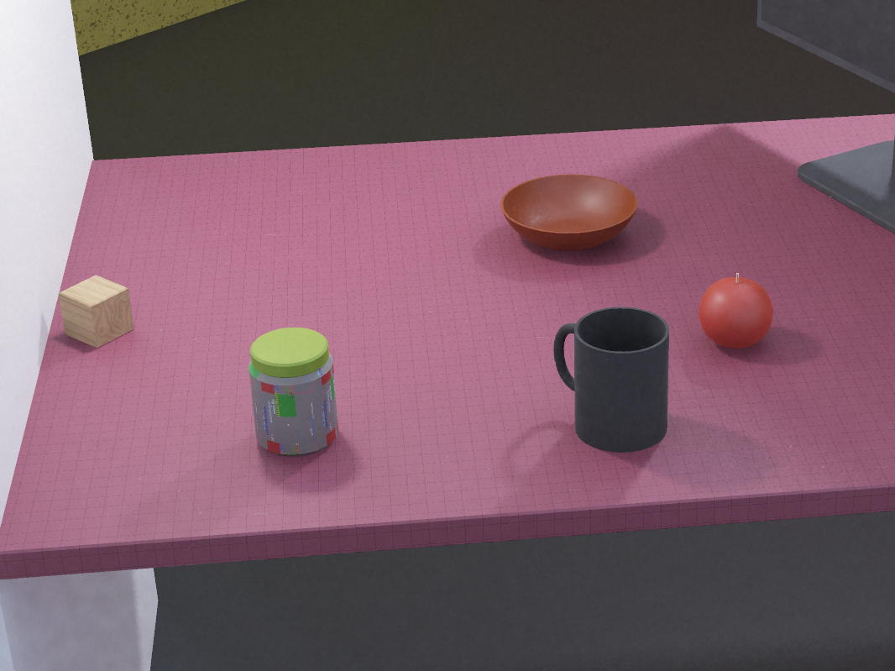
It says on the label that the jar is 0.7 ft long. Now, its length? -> 0.7 ft.
